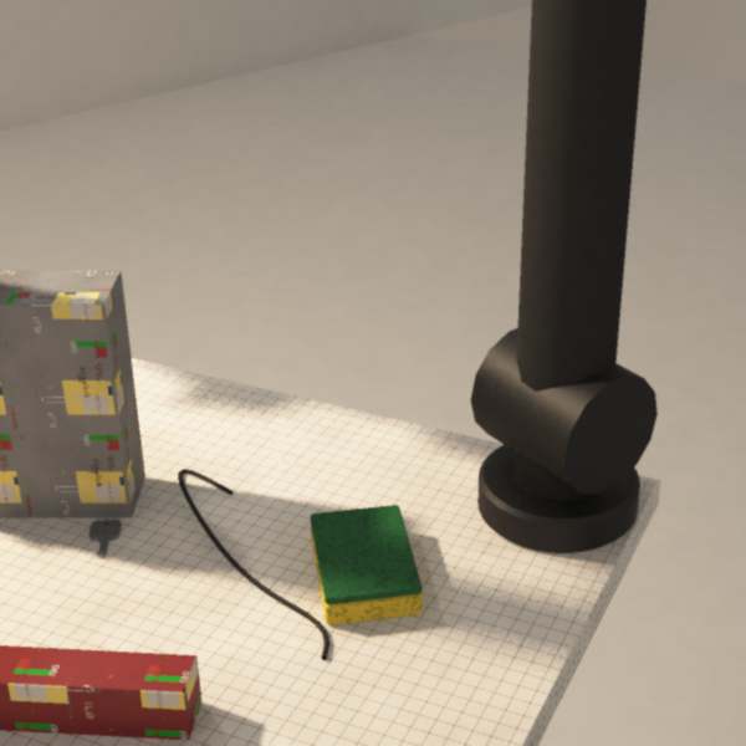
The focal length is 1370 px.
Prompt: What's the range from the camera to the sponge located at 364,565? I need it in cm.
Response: About 106.6 centimeters from the camera.

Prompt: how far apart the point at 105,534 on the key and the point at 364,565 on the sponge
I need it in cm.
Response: The distance is about 23 centimeters.

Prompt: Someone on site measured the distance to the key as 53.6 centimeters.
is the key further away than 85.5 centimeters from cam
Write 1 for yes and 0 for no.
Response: 0

